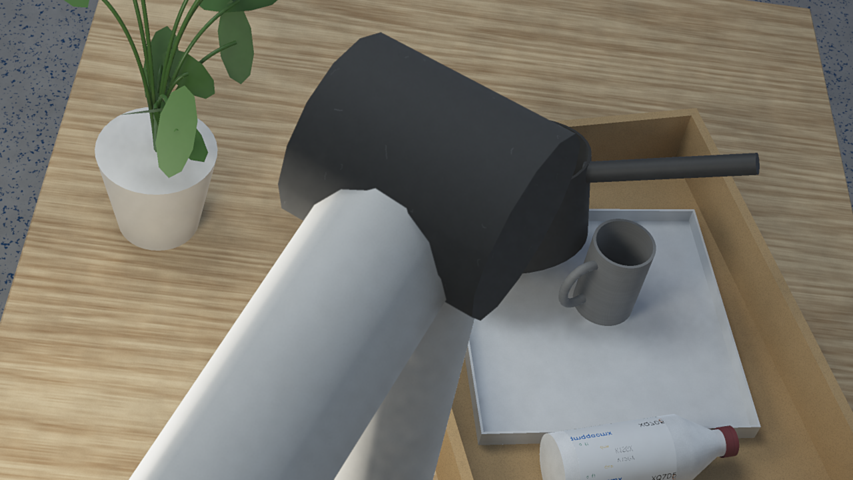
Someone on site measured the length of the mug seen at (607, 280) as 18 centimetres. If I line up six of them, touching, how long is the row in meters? 1.08 m.
